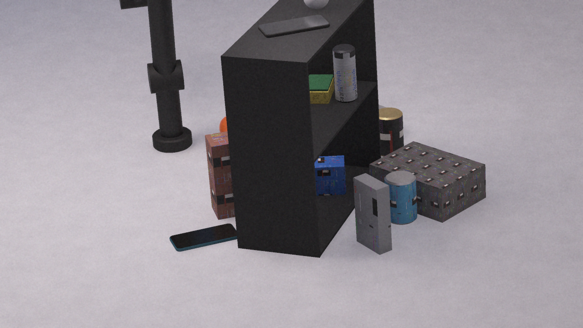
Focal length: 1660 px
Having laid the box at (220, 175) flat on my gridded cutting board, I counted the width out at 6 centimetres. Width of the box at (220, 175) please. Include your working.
True size ~ 6.0 cm (your figure)
Answer: 6.0 cm
